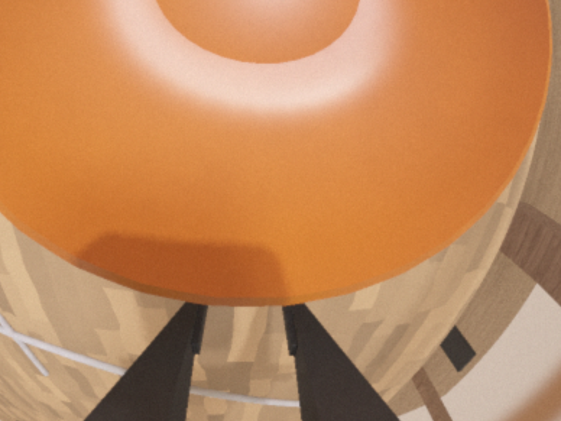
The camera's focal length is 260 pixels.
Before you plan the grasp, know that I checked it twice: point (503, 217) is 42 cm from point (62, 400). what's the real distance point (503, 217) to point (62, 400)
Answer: 42 cm
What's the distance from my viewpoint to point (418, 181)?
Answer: 7 cm
